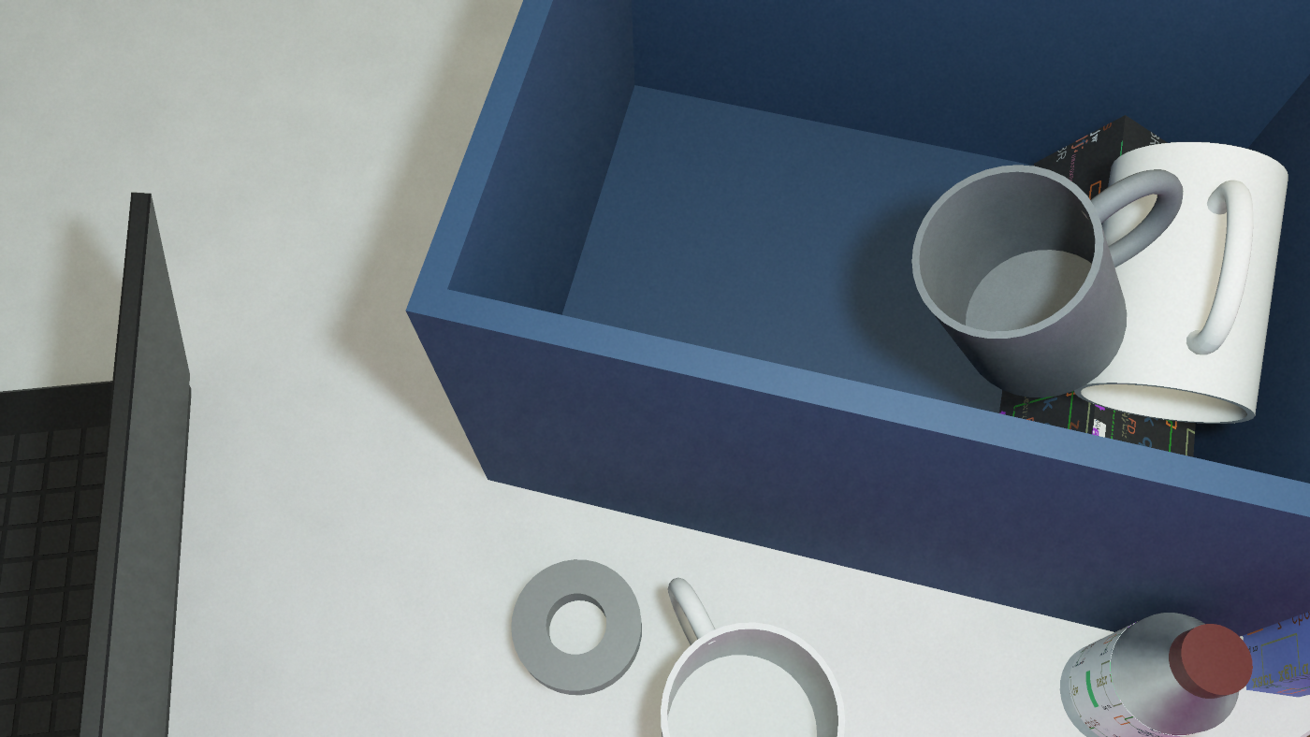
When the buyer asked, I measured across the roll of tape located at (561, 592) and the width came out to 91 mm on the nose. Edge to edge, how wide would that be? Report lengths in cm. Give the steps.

True span ≈ 9.1 cm (as stated)
There's nothing to calculate: the width is 9.1 cm.
